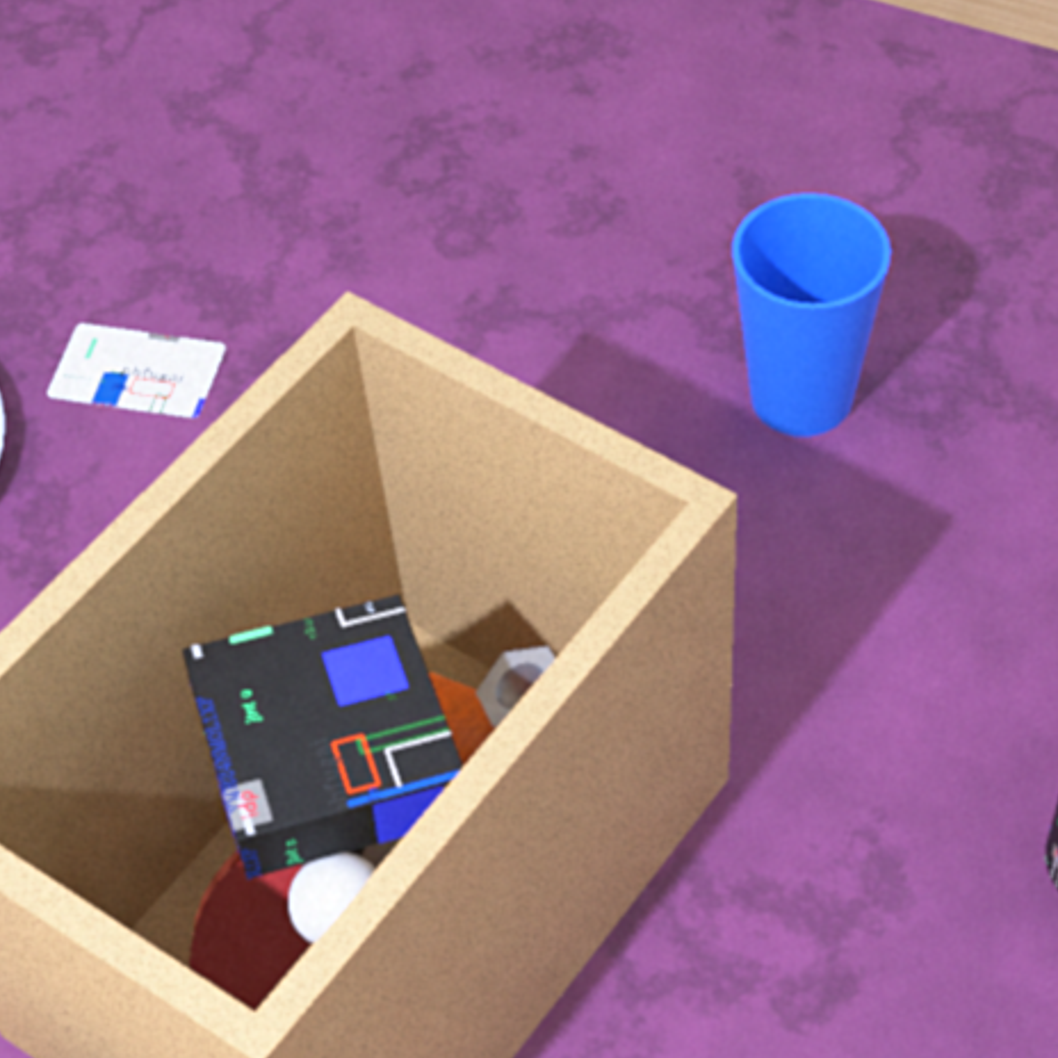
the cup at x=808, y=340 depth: 110.9 centimeters
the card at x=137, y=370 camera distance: 121.1 centimeters
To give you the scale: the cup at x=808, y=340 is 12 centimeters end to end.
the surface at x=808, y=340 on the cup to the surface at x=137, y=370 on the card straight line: 37.8 centimeters
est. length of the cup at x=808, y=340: 12 centimeters
